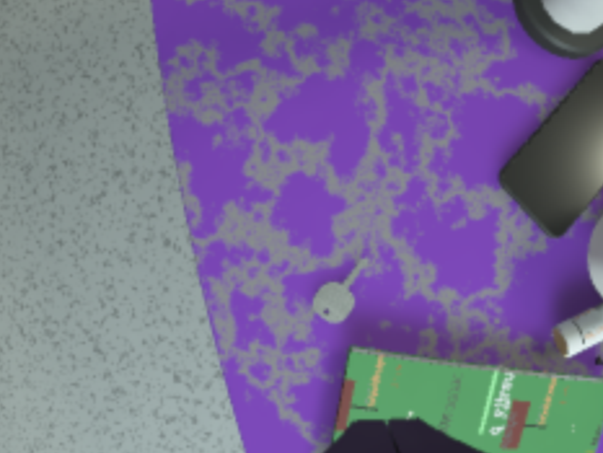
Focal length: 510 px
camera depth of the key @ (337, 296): 356 millimetres
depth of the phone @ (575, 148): 341 millimetres
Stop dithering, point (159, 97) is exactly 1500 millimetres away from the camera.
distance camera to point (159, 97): 1500 millimetres
